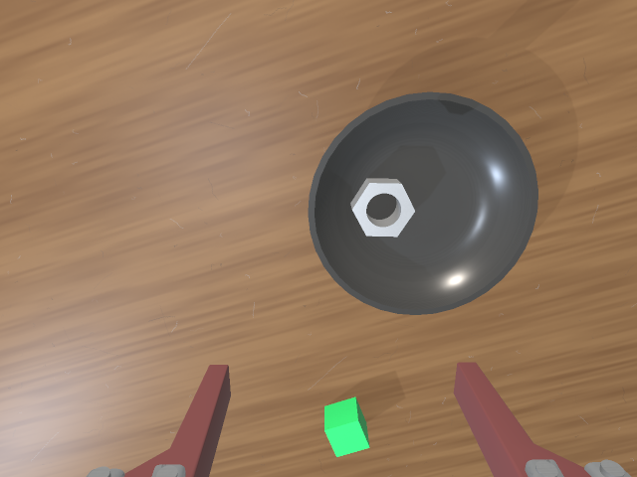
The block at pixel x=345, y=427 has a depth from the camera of 23.5 cm.
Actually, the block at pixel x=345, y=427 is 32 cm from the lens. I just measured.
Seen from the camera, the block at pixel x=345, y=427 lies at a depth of 32 cm.
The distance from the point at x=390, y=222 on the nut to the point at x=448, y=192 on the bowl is 4.6 cm.
